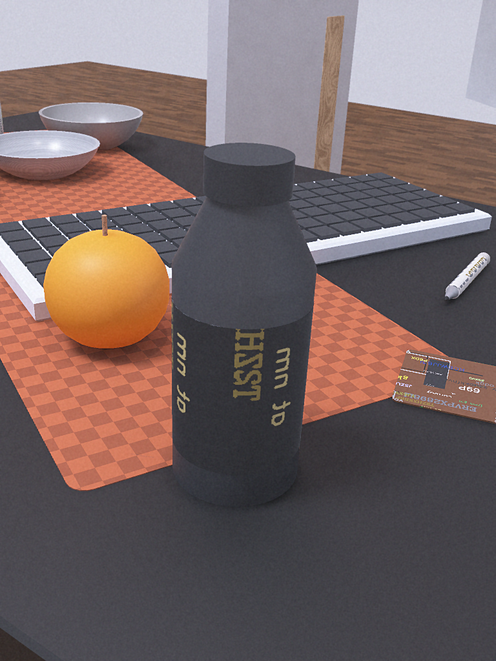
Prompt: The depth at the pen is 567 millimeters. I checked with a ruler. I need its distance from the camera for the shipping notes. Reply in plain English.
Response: The pen is at a depth of 567 millimeters.

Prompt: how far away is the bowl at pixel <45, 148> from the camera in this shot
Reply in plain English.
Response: In camera coordinates, the bowl at pixel <45, 148> has a depth of 839 millimeters.

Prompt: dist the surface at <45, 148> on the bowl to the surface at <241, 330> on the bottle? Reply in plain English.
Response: Going straight from the surface at <45, 148> on the bowl to the surface at <241, 330> on the bottle covers 632 millimeters.

